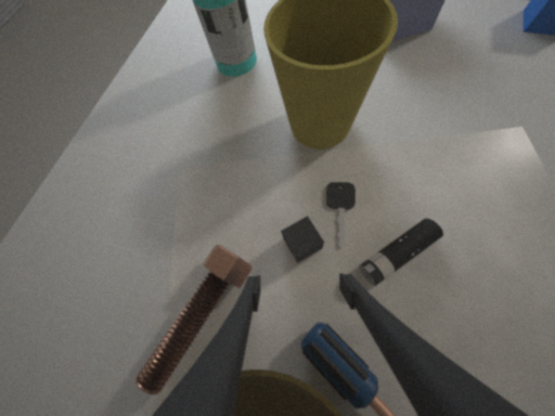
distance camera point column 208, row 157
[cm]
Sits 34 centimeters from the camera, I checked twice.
34 centimeters
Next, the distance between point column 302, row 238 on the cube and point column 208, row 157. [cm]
17.7 centimeters
